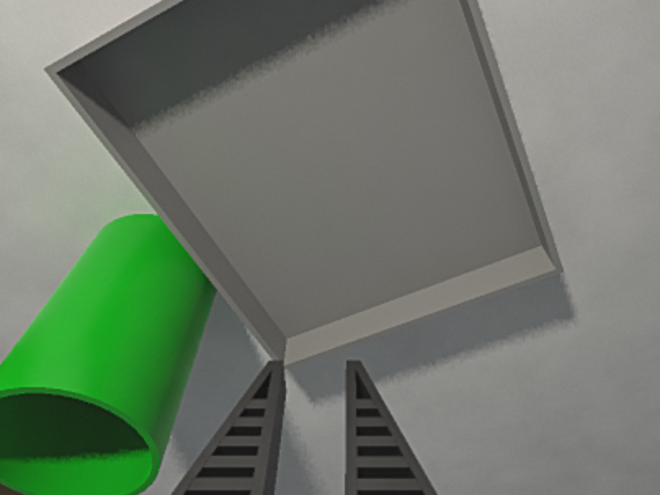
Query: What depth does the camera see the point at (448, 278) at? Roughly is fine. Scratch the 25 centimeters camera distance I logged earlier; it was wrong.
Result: 29 centimeters
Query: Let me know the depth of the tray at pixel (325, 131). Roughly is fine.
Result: 24 centimeters
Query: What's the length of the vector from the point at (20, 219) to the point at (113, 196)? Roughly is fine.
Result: 5 centimeters
